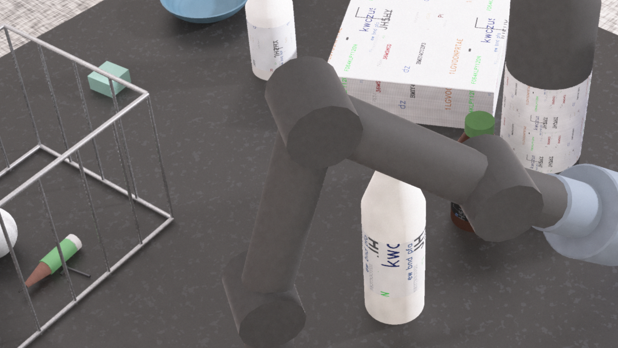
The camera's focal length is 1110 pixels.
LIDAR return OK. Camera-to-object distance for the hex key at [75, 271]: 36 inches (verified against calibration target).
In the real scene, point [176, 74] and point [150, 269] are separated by 10.4 inches, point to point.
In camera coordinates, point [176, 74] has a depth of 43.6 inches.
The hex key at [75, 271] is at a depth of 36 inches.
